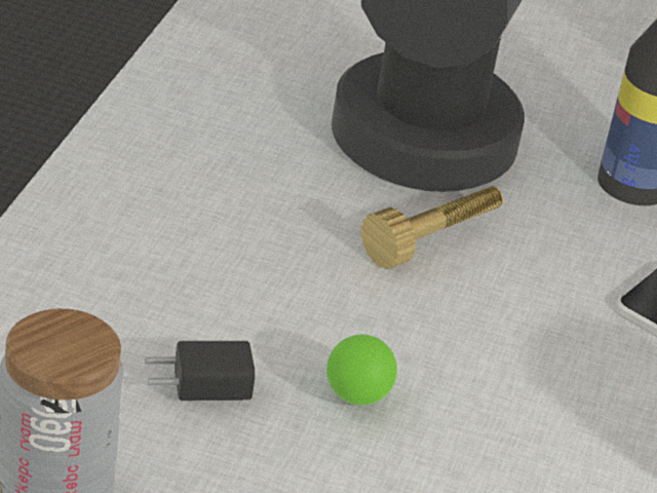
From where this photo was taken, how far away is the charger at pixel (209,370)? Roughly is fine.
122 cm
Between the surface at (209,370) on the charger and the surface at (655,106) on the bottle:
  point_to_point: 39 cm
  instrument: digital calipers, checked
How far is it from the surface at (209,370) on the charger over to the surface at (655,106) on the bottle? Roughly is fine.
39 cm
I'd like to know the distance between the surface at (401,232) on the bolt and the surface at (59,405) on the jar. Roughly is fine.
34 cm
